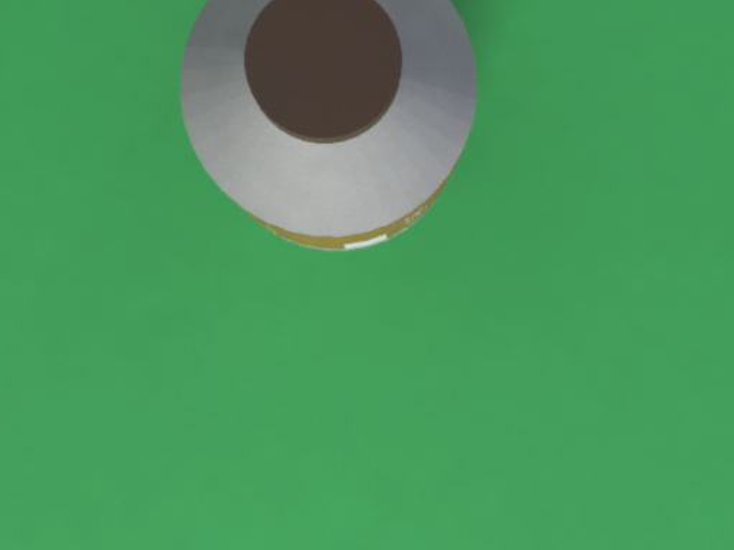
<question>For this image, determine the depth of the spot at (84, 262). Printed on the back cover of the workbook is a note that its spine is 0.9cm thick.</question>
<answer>~56.4cm.</answer>
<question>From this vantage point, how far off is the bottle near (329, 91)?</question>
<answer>~41.7cm.</answer>
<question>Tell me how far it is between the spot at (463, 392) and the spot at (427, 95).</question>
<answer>~13.6cm.</answer>
